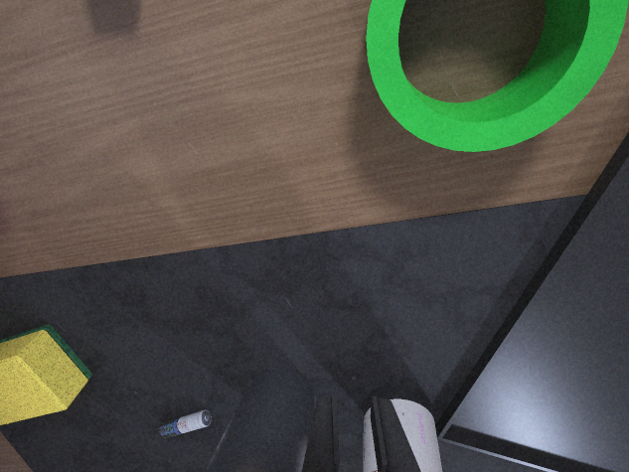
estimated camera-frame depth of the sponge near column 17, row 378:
332 mm
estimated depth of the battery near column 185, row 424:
379 mm
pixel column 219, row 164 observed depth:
270 mm
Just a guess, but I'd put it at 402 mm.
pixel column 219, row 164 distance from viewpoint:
270 mm
